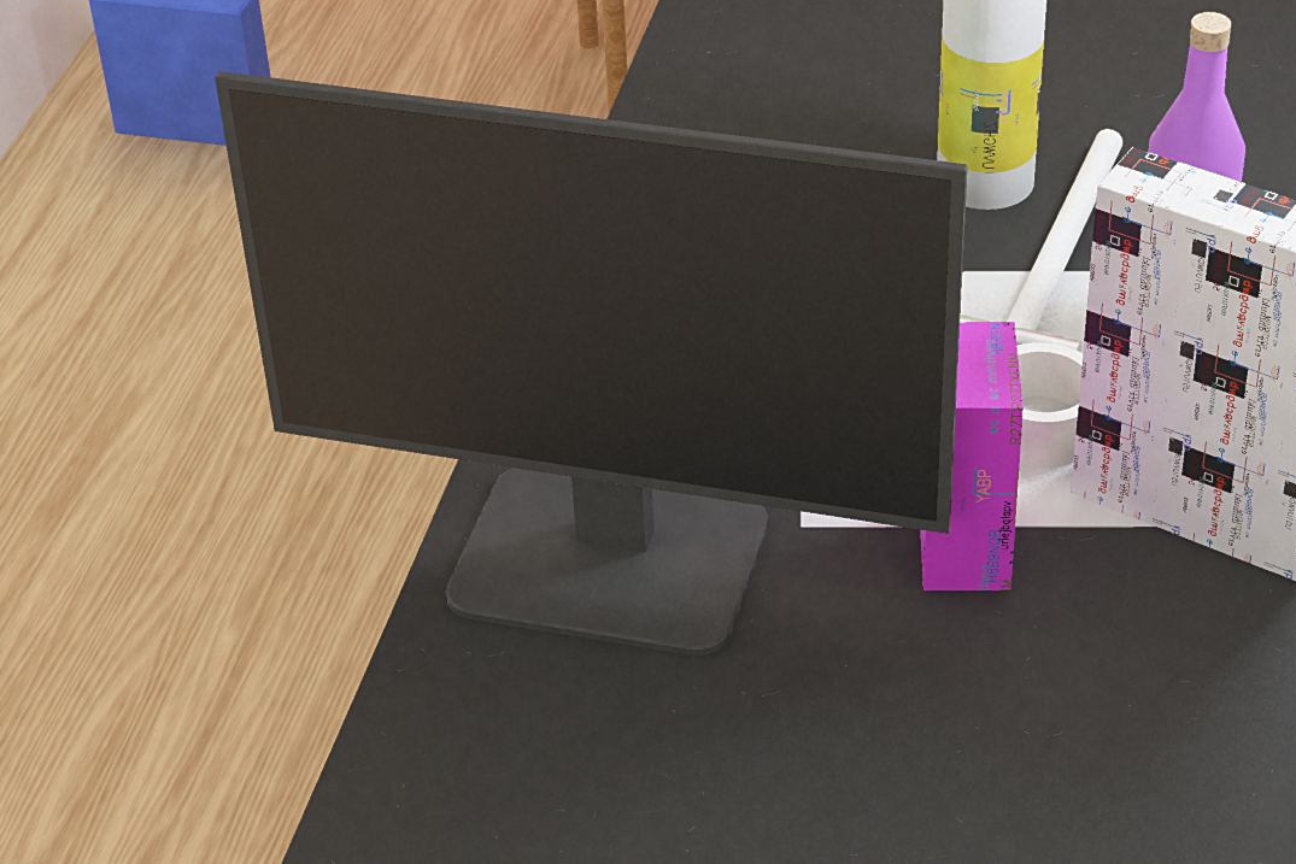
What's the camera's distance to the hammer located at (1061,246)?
230cm
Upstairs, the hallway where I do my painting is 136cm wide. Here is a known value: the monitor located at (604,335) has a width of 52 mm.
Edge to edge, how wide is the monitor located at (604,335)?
It looks closer to 52cm, so I'd double-check that 52 mm.
